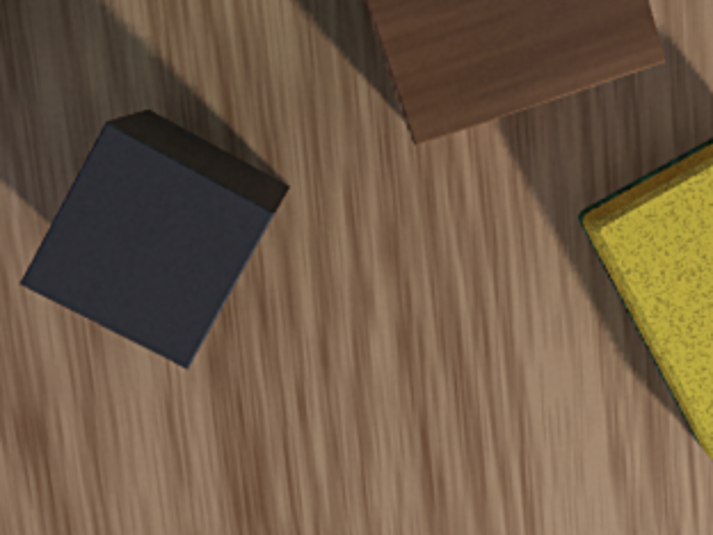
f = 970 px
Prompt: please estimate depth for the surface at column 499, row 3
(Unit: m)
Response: 0.236

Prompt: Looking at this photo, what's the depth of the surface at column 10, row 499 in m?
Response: 0.356

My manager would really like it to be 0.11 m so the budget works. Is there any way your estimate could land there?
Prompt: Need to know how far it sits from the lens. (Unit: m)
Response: 0.356

